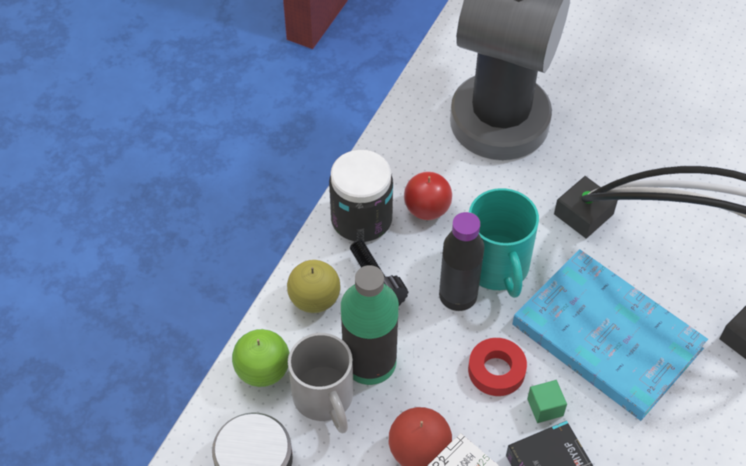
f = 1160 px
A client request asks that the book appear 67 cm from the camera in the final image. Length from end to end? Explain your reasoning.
Depth: about 133.2 cm
Endpoints: (545, 283), (675, 380)
Apparent size = sqrt((675 - 545)^2 + (380 - 283)^2) = 162 px
True size = depth * apparent size / focal length = 133.2 * 162 / 1160 = 18.6 cm
